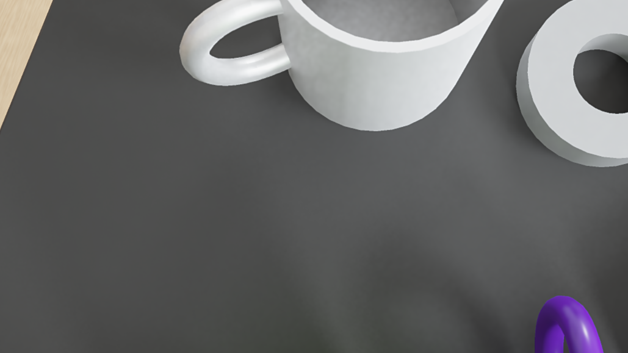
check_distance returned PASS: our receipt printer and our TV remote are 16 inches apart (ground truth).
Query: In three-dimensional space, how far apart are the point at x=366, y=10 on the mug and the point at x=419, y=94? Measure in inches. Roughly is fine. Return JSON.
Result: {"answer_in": 3}
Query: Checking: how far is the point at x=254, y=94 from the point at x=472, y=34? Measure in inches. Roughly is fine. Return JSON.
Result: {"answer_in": 5}
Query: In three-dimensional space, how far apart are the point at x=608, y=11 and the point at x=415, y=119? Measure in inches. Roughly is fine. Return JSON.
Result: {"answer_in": 3}
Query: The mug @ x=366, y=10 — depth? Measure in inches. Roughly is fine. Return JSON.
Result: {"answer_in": 13}
